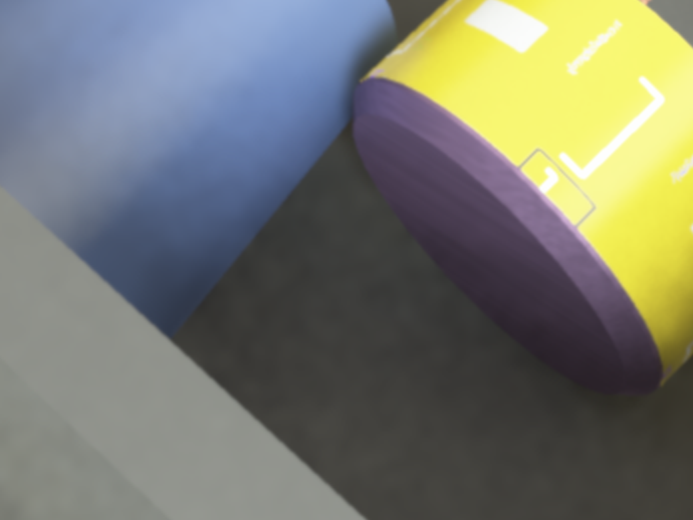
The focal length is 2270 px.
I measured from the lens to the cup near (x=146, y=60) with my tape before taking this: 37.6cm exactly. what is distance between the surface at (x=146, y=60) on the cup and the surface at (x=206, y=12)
1.4cm
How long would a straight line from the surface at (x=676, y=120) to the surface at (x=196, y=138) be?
7.9cm
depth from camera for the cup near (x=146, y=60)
37.6cm
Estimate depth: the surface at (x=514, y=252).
37.8cm
